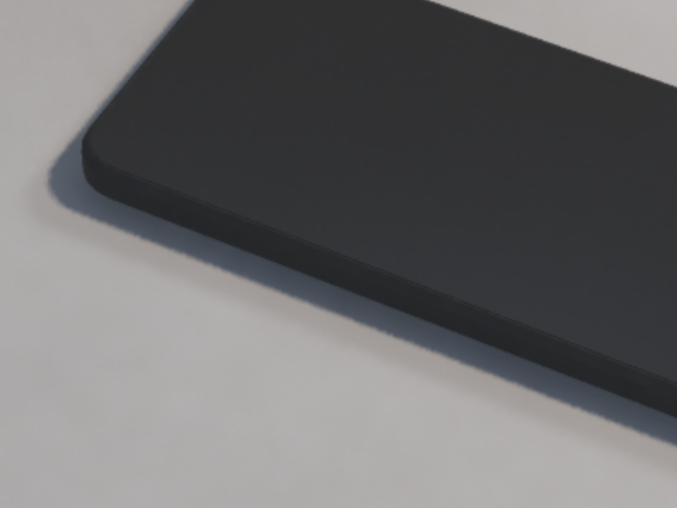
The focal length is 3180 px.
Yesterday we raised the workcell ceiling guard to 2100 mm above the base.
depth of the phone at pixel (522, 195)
597 mm
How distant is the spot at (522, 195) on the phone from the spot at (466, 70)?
35 mm
